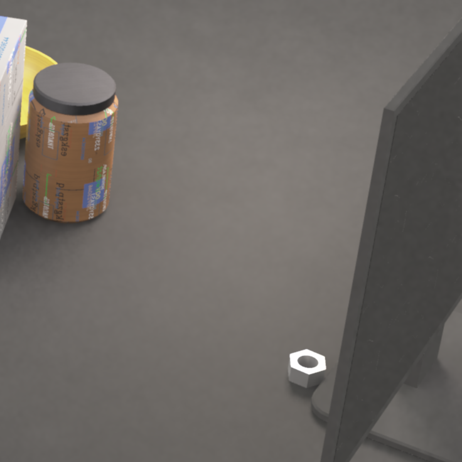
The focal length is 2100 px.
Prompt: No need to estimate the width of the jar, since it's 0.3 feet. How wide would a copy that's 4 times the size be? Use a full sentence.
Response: Going by the figure you gave, it's 1.2 feet.

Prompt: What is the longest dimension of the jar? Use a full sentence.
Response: Along its longest axis, the jar measures 0.5 feet.

